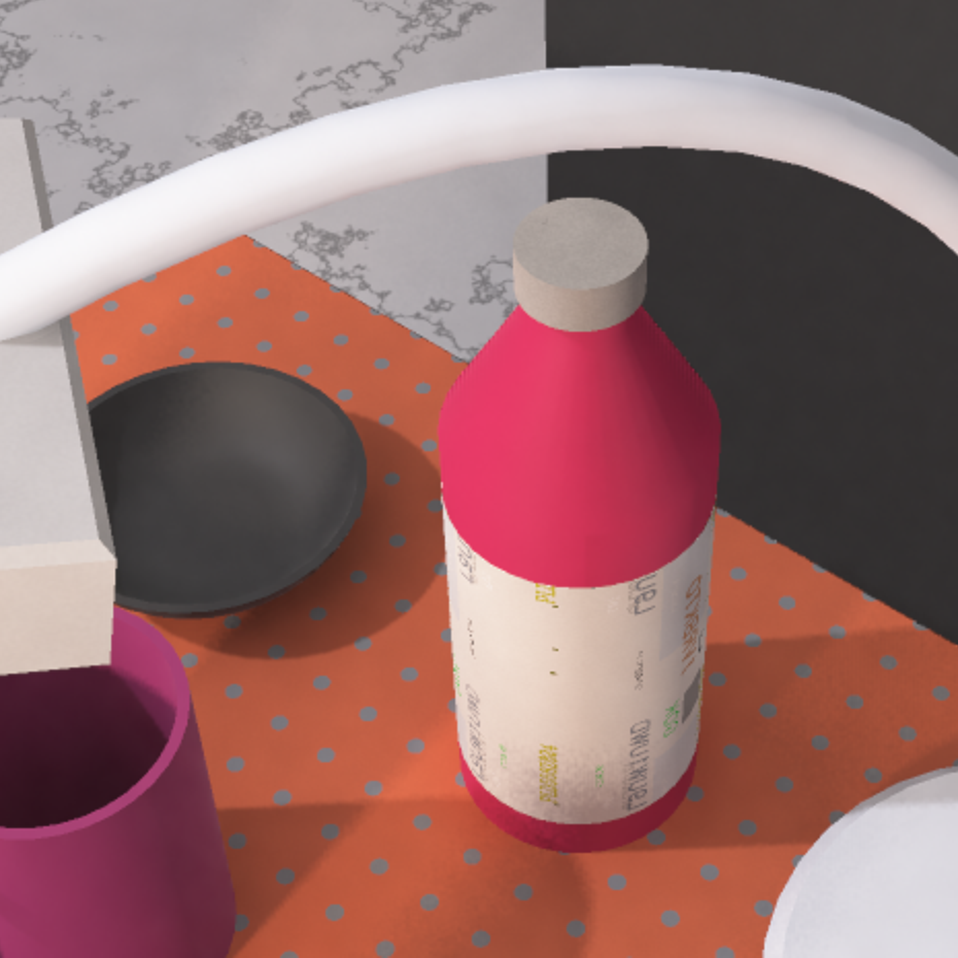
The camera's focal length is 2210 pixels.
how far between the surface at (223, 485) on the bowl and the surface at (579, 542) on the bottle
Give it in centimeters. 21.8 cm.
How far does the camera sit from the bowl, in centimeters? 70.1 cm.
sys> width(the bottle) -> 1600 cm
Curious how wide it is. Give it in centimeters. 1600 cm can't be right. It looks like about 6.6 cm.
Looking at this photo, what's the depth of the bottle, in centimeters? 51.5 cm.
